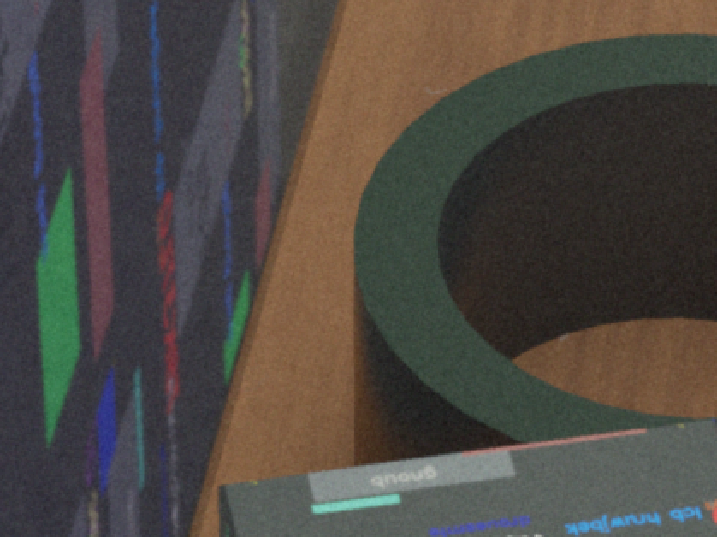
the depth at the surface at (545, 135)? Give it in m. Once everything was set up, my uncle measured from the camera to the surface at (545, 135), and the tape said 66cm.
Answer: 0.66
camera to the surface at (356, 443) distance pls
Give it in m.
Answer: 0.651
